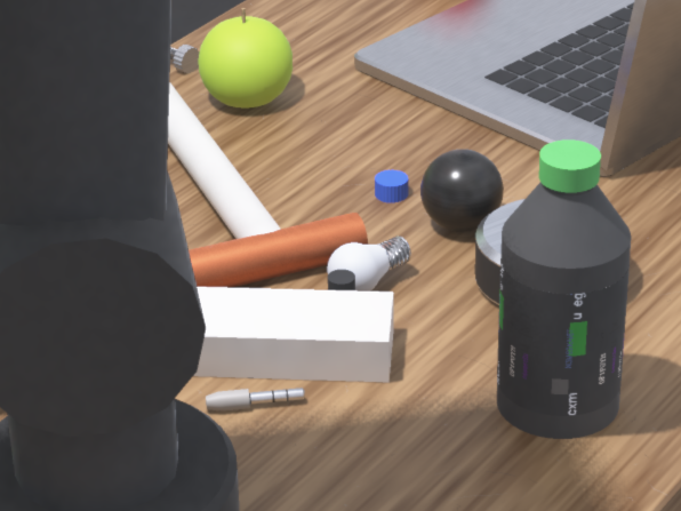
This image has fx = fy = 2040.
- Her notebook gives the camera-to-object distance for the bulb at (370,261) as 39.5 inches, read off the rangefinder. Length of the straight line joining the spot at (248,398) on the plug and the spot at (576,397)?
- 5.9 inches
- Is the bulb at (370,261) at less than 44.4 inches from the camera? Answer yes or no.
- yes
